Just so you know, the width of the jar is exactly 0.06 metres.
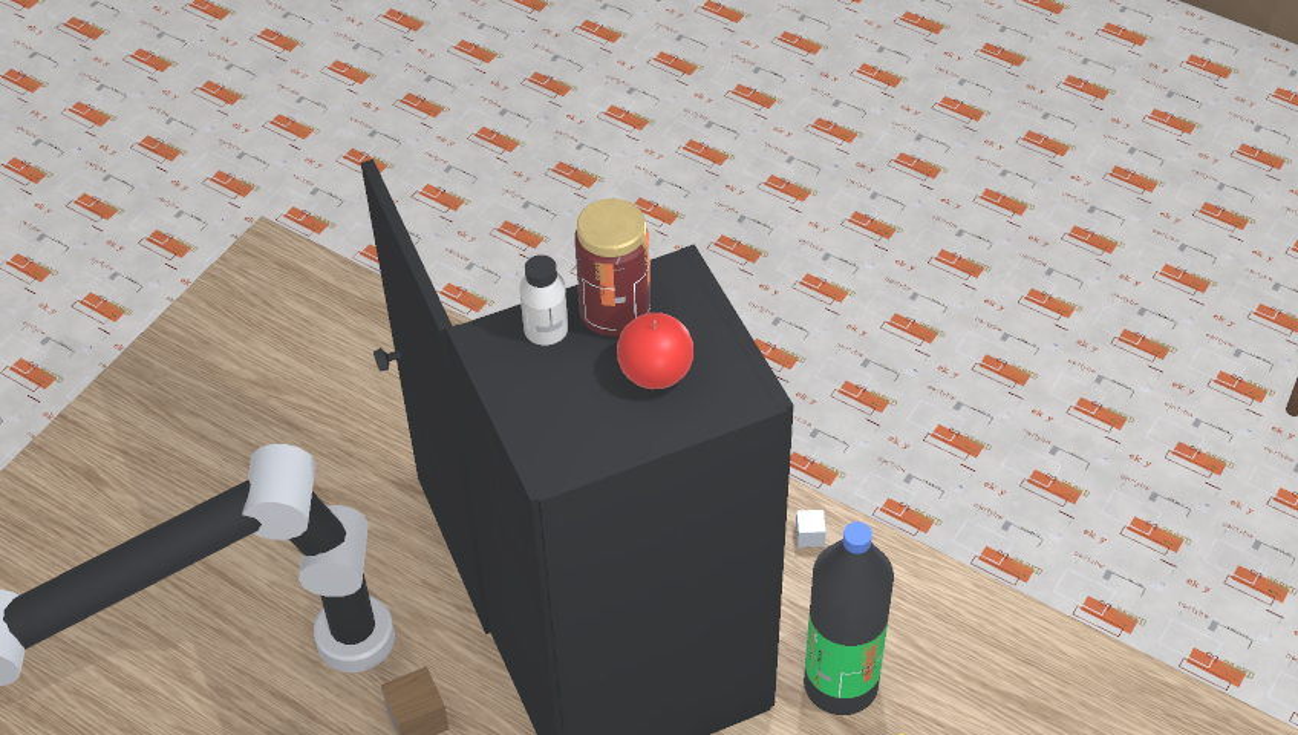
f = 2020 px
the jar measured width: 0.06 metres
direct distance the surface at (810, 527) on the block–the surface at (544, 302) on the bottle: 0.62 metres
